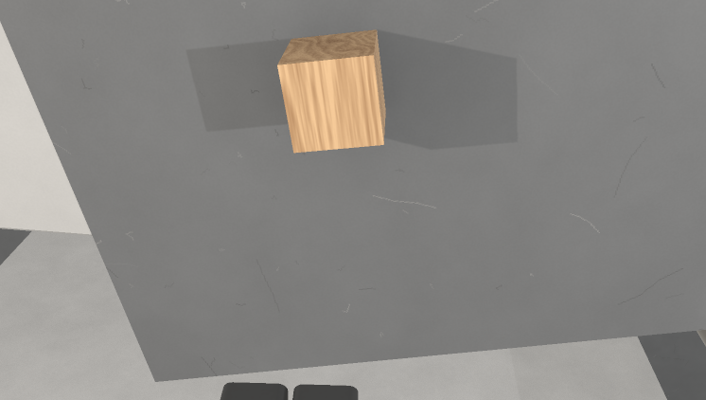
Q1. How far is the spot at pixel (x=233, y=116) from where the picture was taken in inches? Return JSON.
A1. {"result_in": 9.8}

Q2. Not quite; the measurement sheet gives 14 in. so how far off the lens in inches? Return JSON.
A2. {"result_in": 14}

